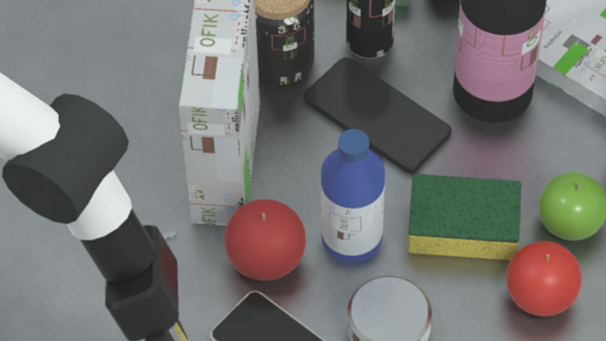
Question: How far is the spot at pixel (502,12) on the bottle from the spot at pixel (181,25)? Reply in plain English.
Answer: It's about 0.41 m.

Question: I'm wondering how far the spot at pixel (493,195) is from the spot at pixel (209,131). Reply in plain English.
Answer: approx 0.31 m

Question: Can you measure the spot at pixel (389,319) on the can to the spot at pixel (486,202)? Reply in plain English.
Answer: Looks like 0.17 m.

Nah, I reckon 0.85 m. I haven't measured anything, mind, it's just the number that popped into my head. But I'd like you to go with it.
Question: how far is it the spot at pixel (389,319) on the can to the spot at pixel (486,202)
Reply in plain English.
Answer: Straight line: 0.17 m.

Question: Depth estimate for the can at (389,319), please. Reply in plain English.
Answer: 1.96 m or so.

